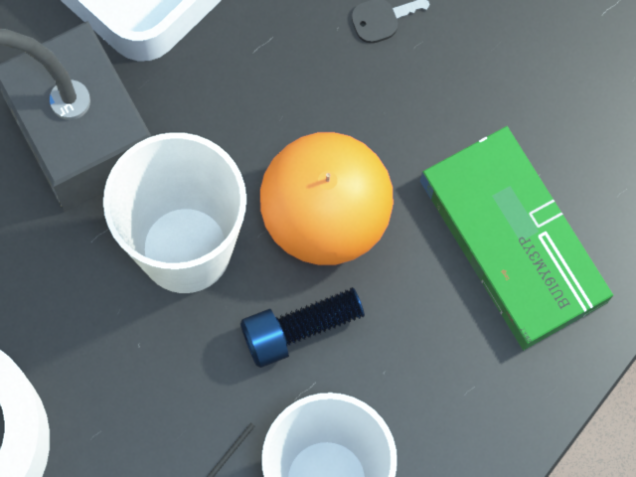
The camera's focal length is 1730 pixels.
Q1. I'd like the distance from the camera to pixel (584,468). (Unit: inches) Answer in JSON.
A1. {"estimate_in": 68.5}

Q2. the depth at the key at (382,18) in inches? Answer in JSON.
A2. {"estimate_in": 43.3}

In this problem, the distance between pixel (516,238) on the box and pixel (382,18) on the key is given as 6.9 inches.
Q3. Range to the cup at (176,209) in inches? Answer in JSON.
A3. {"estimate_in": 43.1}

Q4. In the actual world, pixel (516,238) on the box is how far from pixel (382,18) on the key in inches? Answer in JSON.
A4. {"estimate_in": 6.9}

